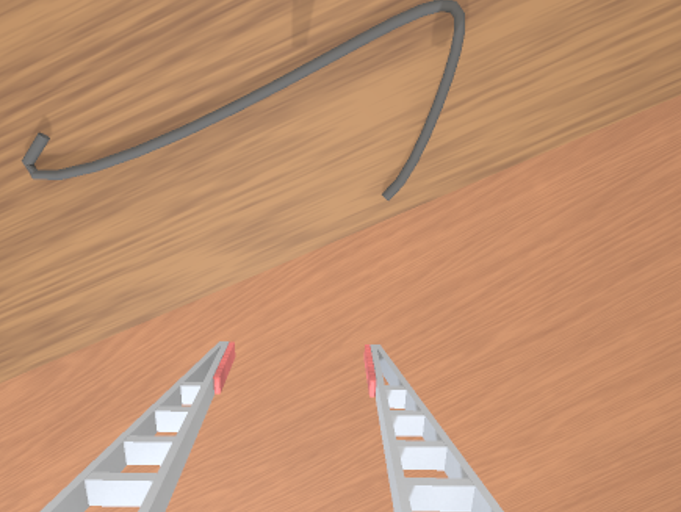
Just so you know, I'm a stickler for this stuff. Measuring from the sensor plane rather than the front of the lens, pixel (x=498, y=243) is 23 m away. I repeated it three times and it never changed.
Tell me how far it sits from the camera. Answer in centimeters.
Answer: I think there's been a mix-up: it looks like 22.7 cm, not 23 m.
